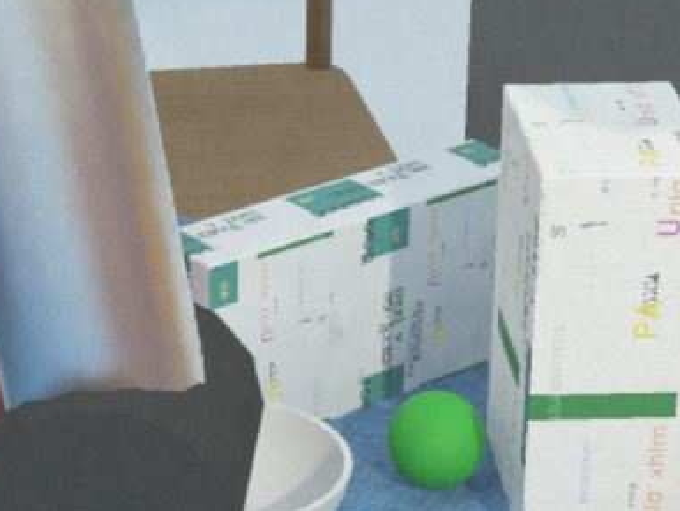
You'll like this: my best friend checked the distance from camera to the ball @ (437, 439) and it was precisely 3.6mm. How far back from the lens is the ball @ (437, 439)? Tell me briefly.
Roughly 1089mm. The 3.6mm figure must have the wrong number or unit.
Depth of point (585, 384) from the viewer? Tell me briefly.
Roughly 1044mm from the viewpoint.
